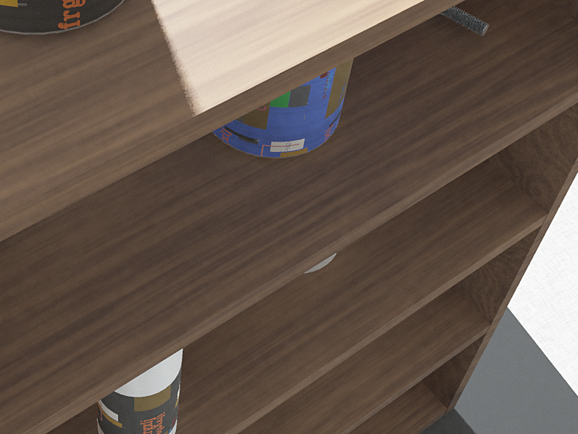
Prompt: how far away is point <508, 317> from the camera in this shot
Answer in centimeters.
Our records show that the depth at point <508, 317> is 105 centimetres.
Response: 105 centimetres.

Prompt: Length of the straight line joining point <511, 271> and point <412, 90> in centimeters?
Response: Roughly 26 centimetres.

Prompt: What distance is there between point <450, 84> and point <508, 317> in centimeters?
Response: Roughly 50 centimetres.

